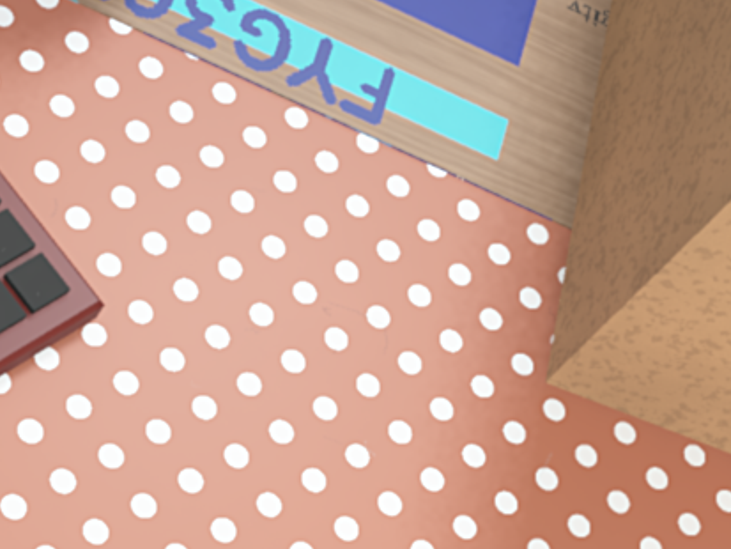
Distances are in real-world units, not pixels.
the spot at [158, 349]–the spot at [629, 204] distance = 17.4cm
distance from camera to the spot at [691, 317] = 91.9cm
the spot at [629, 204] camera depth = 95.4cm
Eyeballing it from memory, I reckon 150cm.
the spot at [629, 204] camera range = 95.4cm
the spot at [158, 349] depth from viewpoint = 91.6cm
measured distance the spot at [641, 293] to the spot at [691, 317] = 2.1cm
